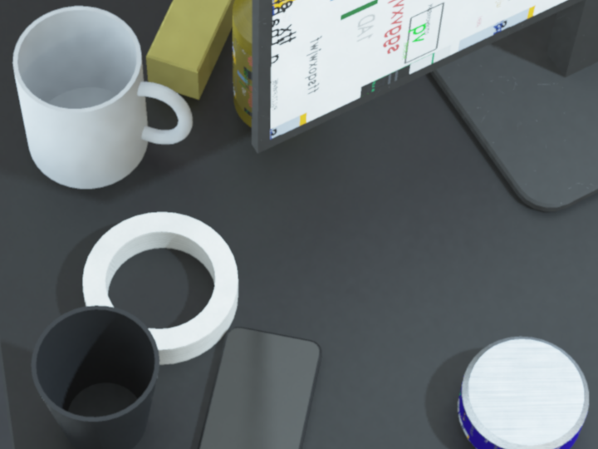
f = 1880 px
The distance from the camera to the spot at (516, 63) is 140.4 centimetres.
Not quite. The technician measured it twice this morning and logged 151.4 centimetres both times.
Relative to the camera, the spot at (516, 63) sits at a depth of 151.4 centimetres.
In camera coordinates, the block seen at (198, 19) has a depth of 149.1 centimetres.
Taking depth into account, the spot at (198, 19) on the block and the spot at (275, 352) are 28.3 centimetres apart.
